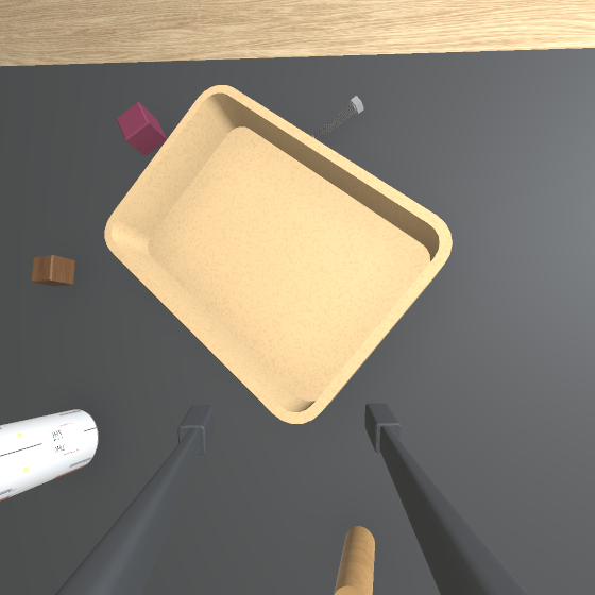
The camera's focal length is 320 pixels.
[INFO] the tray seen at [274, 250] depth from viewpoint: 0.28 m
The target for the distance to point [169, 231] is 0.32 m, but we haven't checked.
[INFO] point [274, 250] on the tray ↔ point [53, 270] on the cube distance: 0.22 m
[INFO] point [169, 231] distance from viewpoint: 0.31 m
